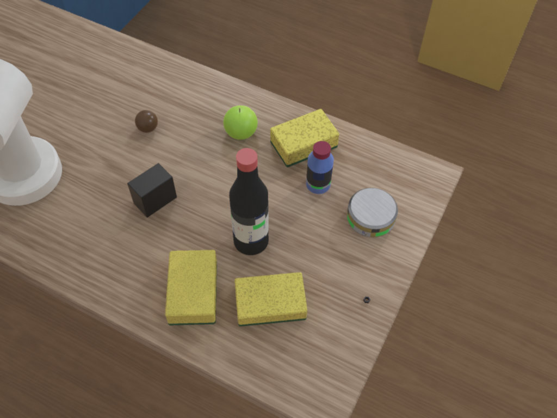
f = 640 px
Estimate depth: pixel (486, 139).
Roughly 222.4 centimetres
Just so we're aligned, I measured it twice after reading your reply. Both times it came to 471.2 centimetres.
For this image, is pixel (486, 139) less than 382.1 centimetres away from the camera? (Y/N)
N
